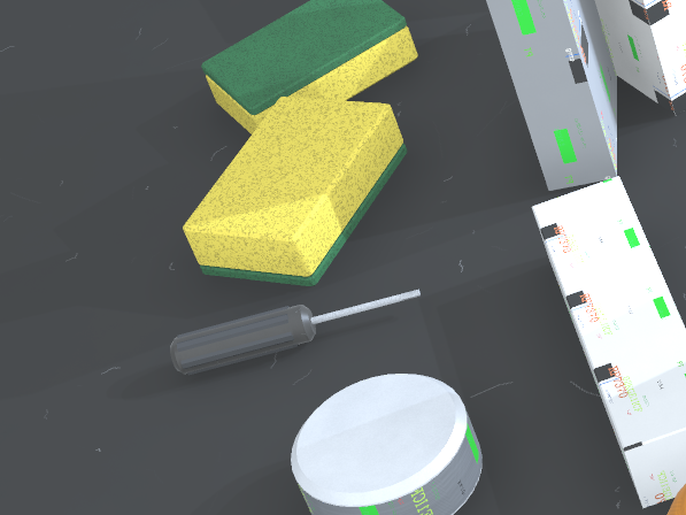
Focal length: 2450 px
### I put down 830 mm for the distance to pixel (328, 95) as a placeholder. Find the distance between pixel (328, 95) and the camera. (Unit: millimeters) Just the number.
1398

